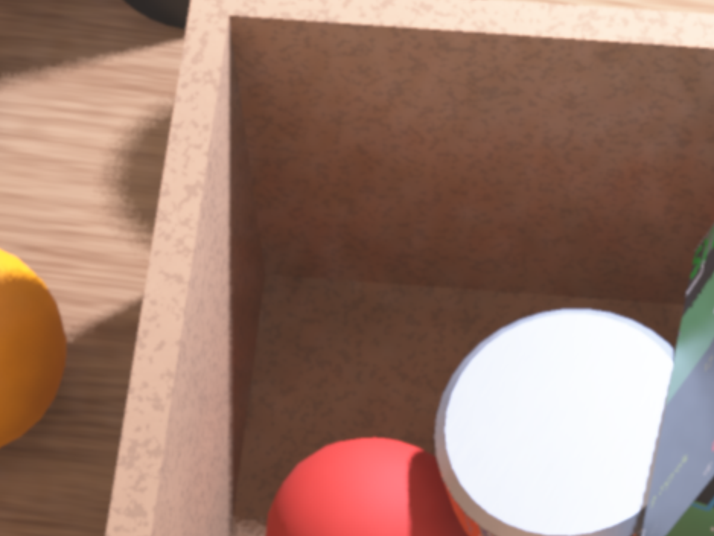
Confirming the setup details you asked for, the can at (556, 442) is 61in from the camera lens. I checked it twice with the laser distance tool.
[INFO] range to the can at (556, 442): 61in
